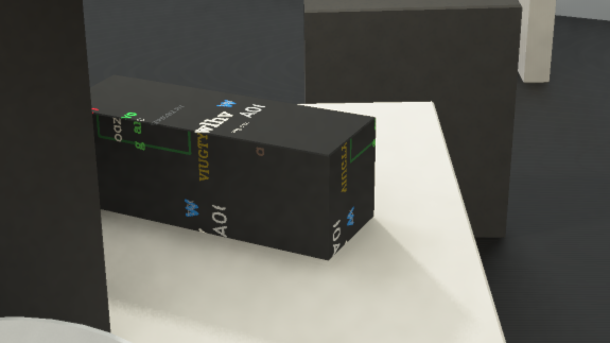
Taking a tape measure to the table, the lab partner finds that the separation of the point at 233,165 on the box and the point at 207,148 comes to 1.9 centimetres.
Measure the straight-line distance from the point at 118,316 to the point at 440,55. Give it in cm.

Approximately 165cm

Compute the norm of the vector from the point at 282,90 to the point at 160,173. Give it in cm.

Approximately 242cm

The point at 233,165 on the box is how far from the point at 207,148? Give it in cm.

1.9cm

